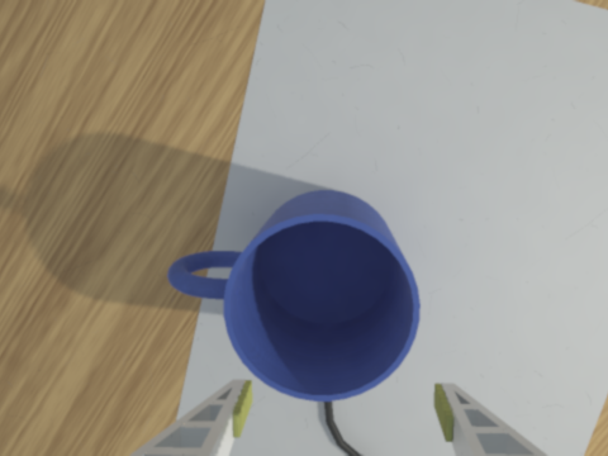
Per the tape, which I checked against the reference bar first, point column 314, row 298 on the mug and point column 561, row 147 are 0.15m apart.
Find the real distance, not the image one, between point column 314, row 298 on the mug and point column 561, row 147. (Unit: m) 0.15
